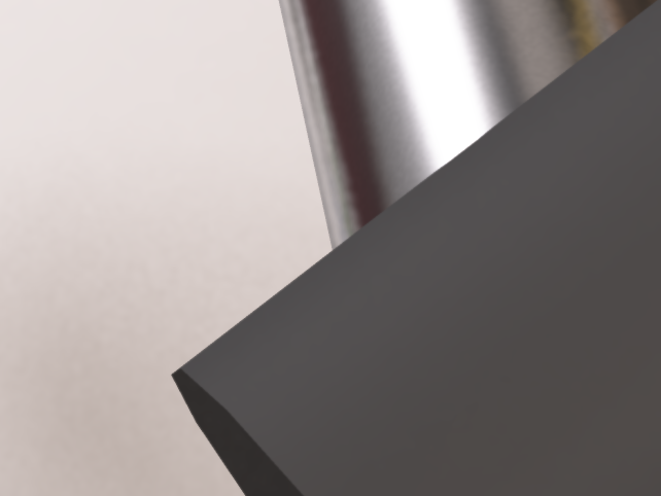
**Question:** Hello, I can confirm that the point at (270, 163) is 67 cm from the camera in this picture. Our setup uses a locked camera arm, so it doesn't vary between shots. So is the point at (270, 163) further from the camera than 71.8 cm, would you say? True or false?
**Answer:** false

